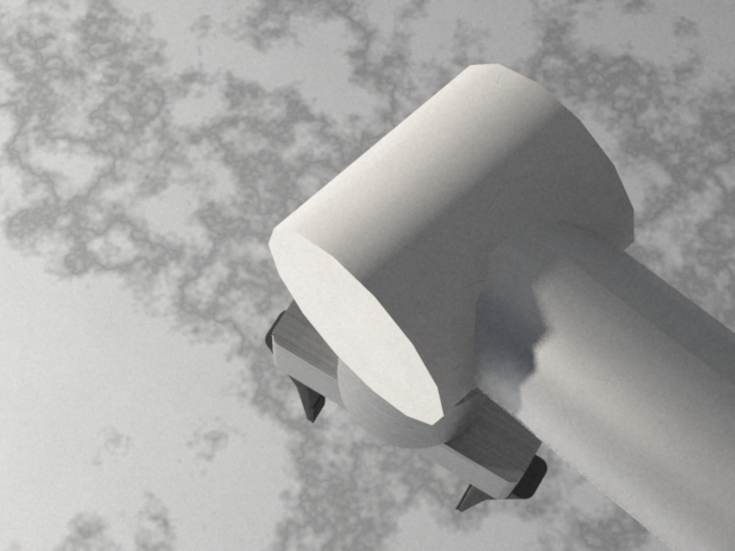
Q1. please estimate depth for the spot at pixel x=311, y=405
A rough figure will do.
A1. 0.59m

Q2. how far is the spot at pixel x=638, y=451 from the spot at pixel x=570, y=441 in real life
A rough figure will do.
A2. 0.02m

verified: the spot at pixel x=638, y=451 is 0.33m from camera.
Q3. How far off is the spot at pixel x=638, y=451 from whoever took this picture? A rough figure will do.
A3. 0.33m

